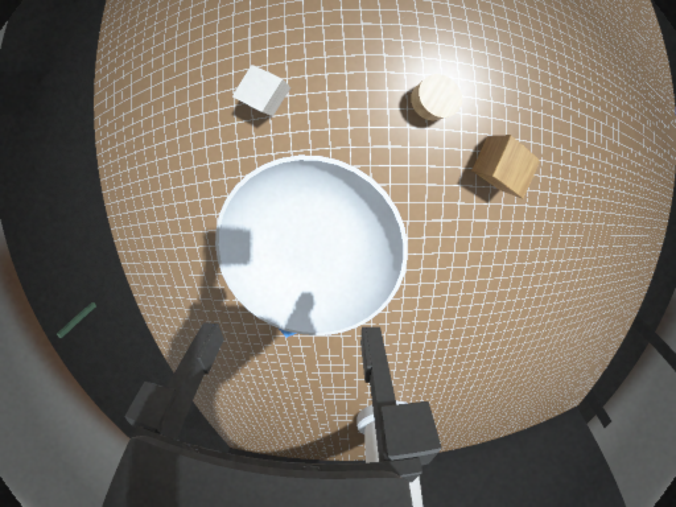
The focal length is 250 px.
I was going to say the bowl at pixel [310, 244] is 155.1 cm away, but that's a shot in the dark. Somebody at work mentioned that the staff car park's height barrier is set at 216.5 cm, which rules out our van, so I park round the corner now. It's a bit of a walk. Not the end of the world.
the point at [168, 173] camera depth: 19.2 cm
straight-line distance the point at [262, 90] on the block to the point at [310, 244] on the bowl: 12.9 cm
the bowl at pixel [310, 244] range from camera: 21.1 cm
